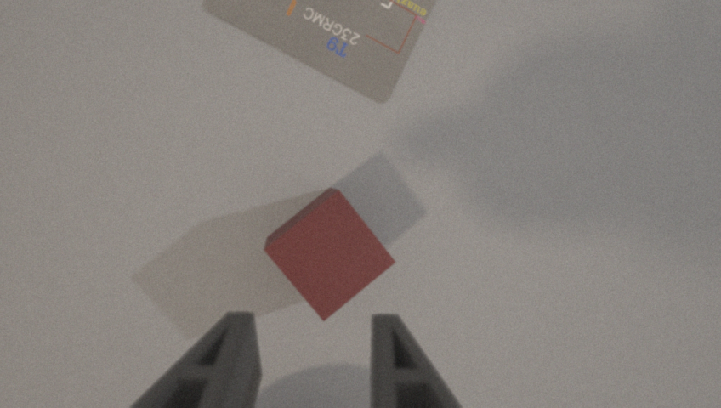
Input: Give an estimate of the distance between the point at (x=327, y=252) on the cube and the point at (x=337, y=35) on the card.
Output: 95 millimeters
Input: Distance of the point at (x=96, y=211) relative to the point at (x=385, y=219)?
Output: 121 millimeters
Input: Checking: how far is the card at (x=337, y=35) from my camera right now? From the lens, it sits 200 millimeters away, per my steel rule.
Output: 200 millimeters
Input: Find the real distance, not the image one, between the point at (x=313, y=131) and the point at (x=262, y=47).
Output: 41 millimeters
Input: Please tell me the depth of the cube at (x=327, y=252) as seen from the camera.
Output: 171 millimeters
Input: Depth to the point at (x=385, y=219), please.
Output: 210 millimeters
